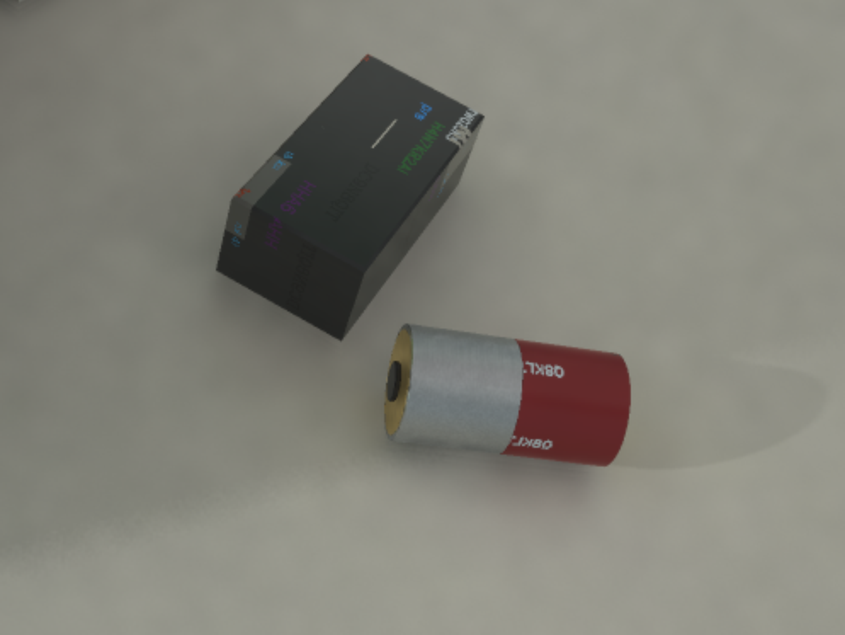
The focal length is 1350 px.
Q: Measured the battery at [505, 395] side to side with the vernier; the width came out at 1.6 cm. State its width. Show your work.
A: Actual size = 1.6 cm (from the question)
There's nothing to calculate: the width is 1.6 cm.
